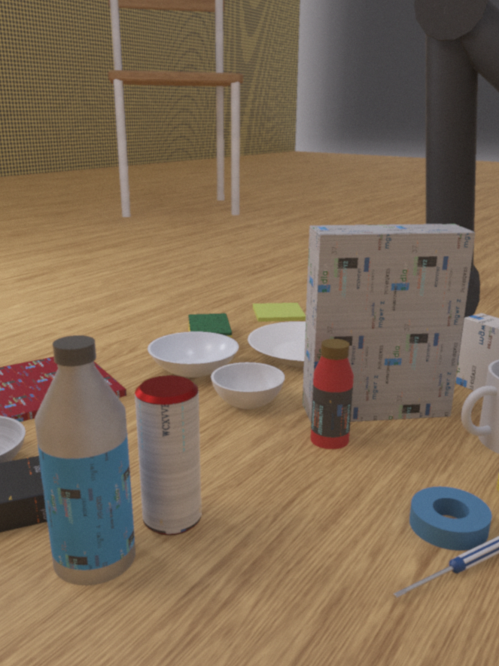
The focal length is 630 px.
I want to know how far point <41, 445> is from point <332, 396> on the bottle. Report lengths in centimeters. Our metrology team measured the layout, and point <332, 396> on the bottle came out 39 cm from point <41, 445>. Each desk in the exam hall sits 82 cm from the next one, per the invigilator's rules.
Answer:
39 cm
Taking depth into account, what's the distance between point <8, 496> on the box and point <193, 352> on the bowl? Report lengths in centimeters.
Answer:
52 cm
